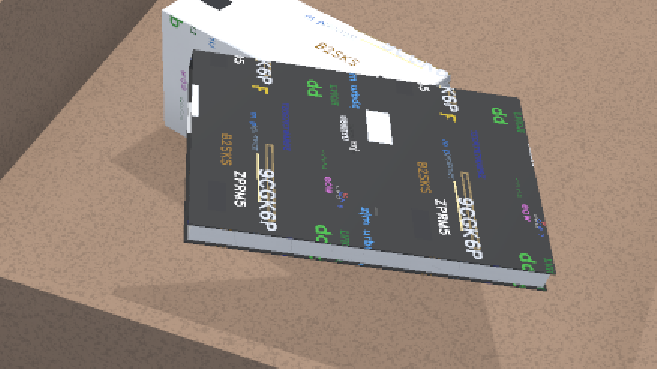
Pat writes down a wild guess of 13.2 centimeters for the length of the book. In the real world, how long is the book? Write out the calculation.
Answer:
Depth ~ 71.6 cm
Endpoints: (186, 145), (538, 193)
Size in the image = sqrt((538 - 186)**2 + (193 - 145)**2) = 355 px
Focal length ~ 1420 px
Real size = depth * size in the image / focal length = 71.6 * 355 / 1420 = 17.9 cm
